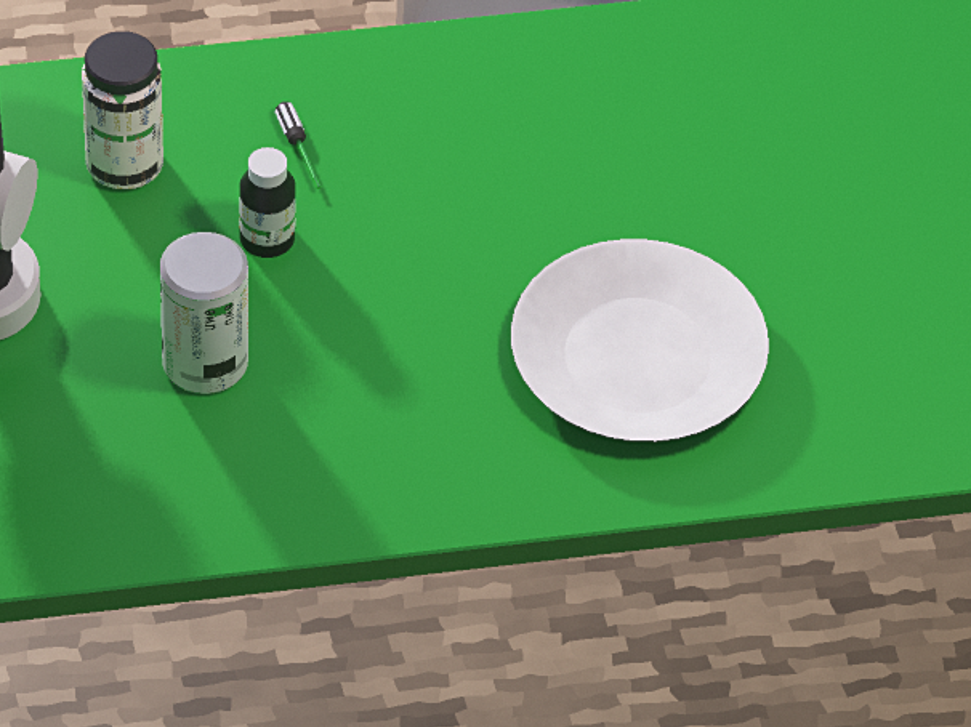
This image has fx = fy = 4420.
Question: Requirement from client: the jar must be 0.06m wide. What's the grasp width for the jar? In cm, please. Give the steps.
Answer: Distance from the camera ~ 344.1 cm
Endpoints: (84, 110), (161, 108)
Apparent span = sqrt((161 - 84)**2 + (110 - 108)**2) = 77 px
Physical span = distance from the camera * apparent span / focal length = 344.1 * 77 / 4420 = 6.0 cm
